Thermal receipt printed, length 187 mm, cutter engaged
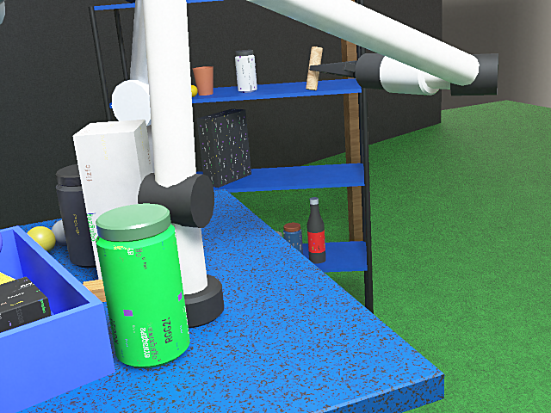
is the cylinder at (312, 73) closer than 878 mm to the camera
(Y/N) N
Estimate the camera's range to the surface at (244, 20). Approx. 4109 mm
